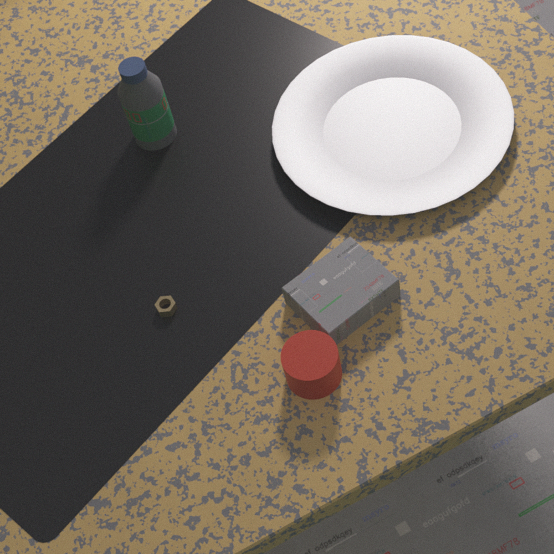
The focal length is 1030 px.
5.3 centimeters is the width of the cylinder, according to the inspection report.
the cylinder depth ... 97 centimeters.
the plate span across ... 26.7 centimeters.
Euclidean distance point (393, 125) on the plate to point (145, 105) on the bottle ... 27.8 centimeters.
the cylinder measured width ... 5.3 centimeters.
